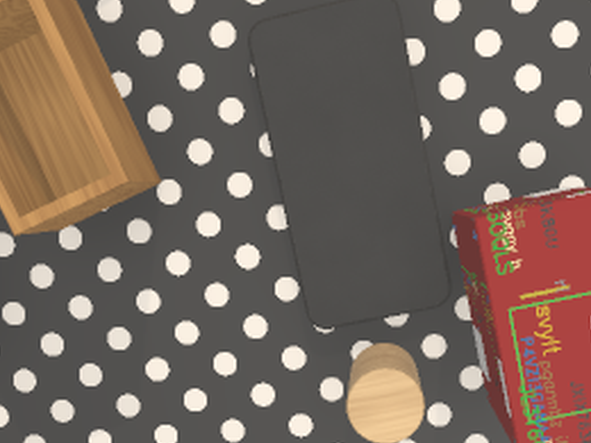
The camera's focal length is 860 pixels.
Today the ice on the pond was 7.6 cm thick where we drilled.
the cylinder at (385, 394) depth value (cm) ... 35.3
